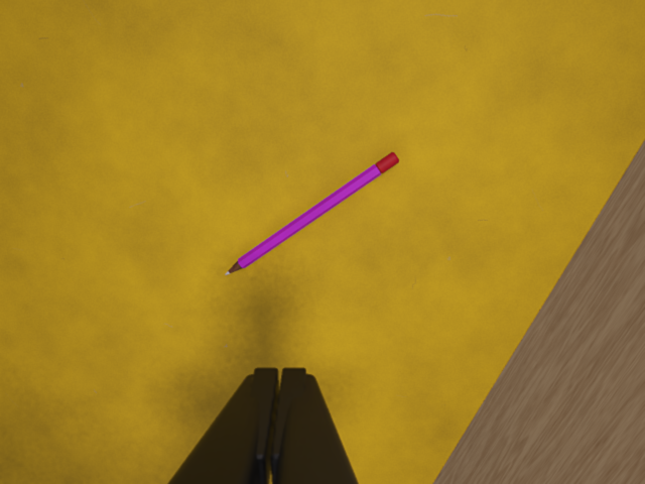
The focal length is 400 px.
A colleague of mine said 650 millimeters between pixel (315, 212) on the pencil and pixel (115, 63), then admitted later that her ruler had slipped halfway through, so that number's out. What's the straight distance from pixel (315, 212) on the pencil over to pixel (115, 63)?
154 millimeters
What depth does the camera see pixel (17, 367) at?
314 millimeters
